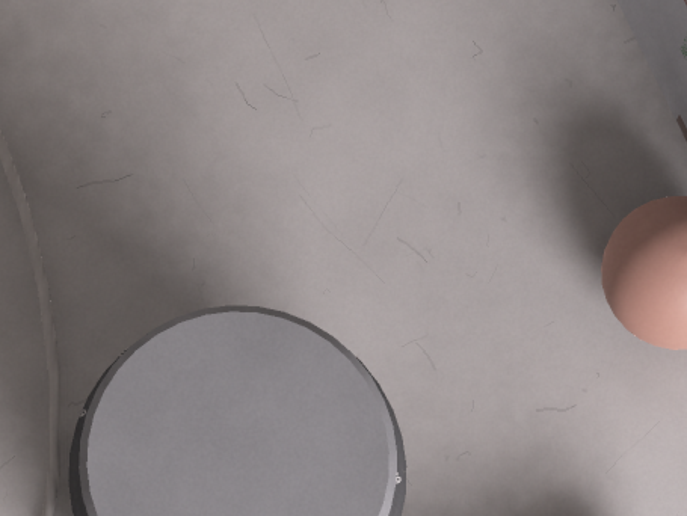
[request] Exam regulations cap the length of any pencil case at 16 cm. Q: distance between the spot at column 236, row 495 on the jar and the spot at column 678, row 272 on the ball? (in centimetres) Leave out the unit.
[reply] 17.4
